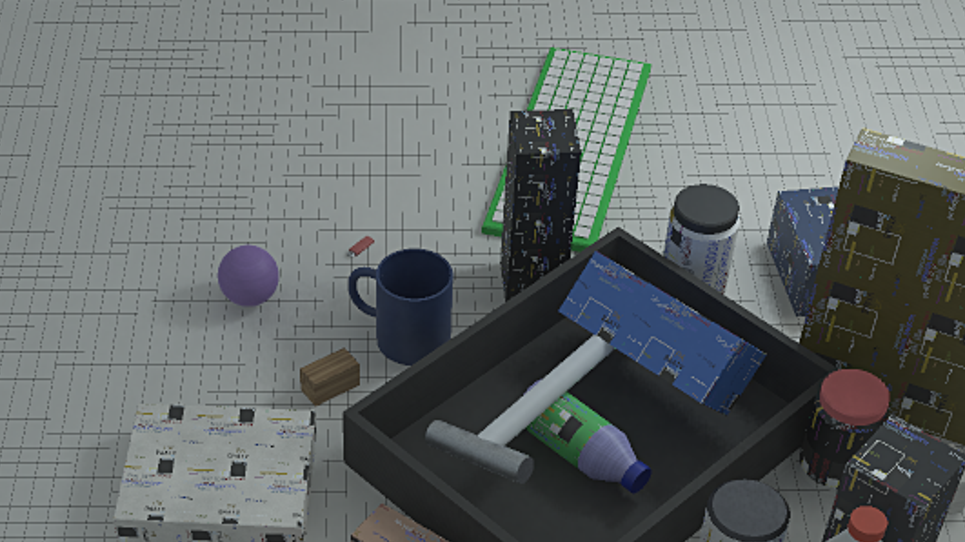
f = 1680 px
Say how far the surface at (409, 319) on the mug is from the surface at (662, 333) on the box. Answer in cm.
Around 26 centimeters

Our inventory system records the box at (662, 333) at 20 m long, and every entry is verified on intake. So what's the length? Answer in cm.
20 m can't be right. It looks like about 20 centimeters.

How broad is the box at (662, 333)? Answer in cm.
Around 7 centimeters

